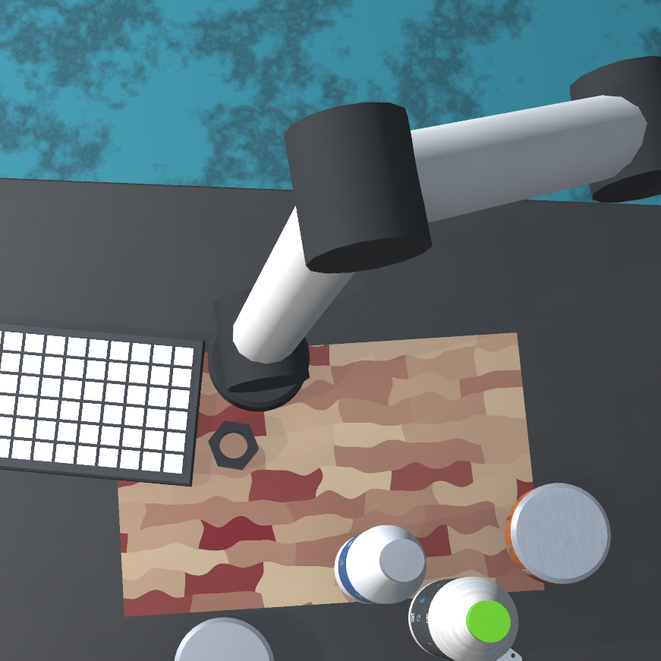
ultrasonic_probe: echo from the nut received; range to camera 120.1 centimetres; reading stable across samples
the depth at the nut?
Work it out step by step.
Distance ≈ 120.1 cm (from the question)
No estimate is needed, so the answer is 120.1 cm.
